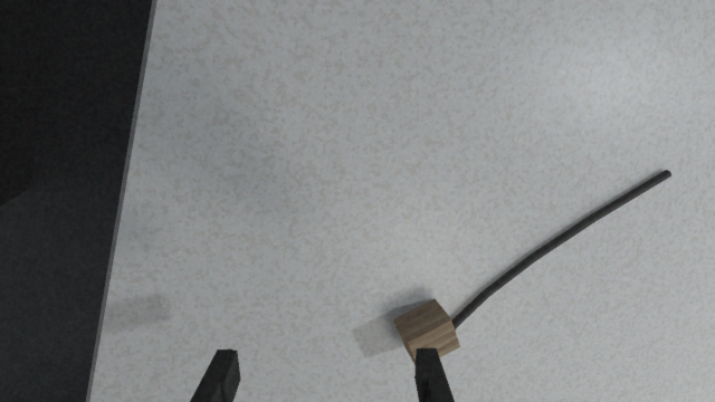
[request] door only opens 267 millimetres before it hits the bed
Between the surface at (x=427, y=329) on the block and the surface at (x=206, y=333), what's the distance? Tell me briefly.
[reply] Close to 106 millimetres.
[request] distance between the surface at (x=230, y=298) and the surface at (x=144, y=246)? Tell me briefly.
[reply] Somewhere around 45 millimetres.
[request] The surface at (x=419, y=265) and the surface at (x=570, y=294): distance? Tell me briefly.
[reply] 105 millimetres or so.
